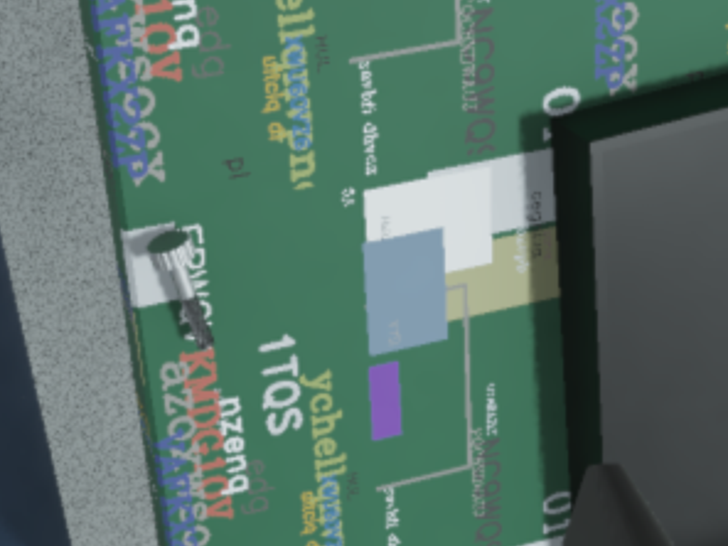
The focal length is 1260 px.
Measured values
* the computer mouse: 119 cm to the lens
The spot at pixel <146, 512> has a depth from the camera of 139.4 cm.
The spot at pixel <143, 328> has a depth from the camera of 40.4 cm.
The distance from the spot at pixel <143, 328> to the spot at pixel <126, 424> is 96.1 cm.
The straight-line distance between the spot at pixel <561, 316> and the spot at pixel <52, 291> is 87.1 cm.
